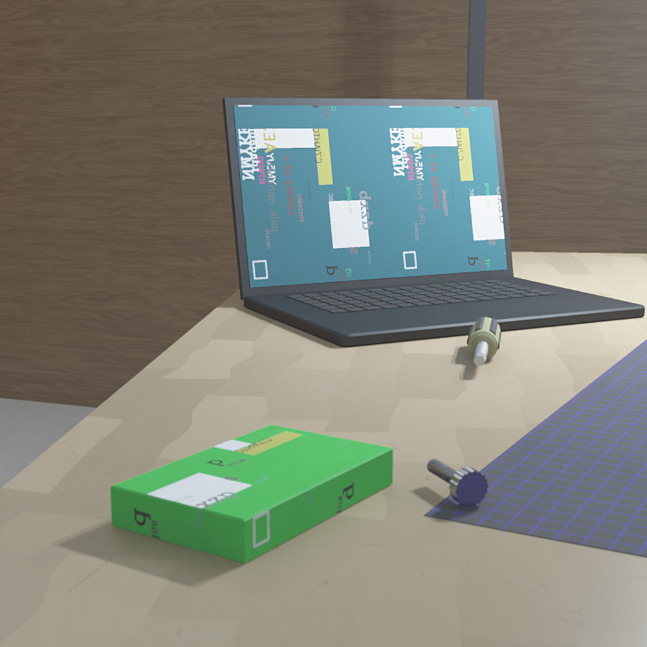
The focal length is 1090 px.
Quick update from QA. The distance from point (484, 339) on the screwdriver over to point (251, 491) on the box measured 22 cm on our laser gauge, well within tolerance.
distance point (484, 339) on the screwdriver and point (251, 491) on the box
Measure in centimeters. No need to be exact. 22 cm
